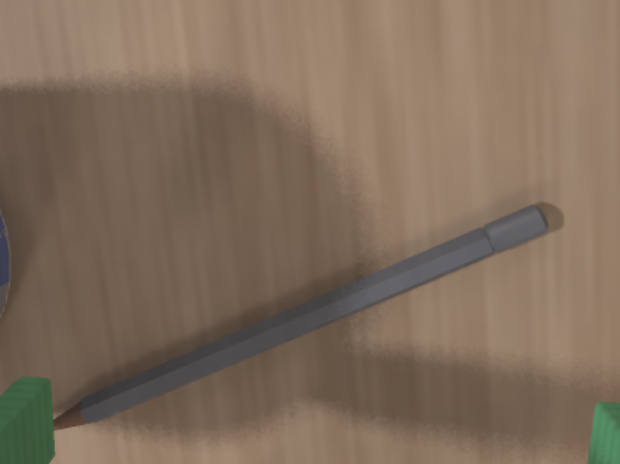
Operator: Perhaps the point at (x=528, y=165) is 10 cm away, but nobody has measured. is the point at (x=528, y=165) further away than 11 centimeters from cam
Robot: Yes
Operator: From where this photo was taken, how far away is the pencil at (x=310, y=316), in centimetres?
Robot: 14.8
